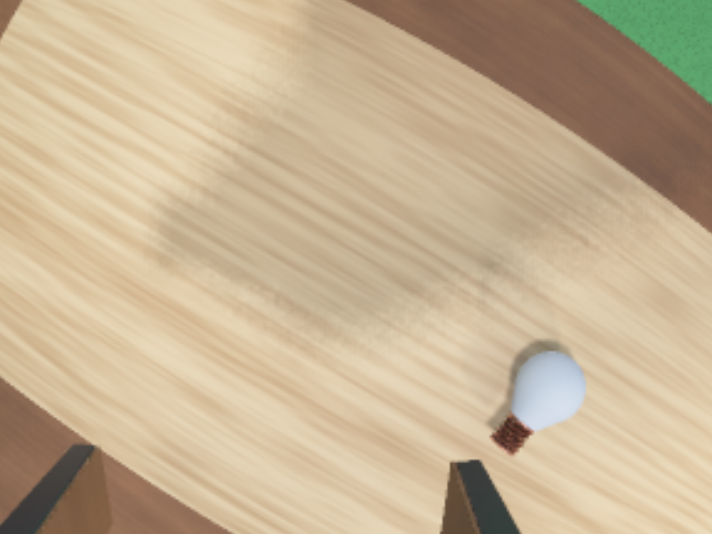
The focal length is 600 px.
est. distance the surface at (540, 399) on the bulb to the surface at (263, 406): 14.2cm
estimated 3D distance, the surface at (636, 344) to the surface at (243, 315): 21cm
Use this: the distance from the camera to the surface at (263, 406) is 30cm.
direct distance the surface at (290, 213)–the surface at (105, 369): 13.4cm
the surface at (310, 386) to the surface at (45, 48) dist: 24.4cm
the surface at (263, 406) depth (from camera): 30cm
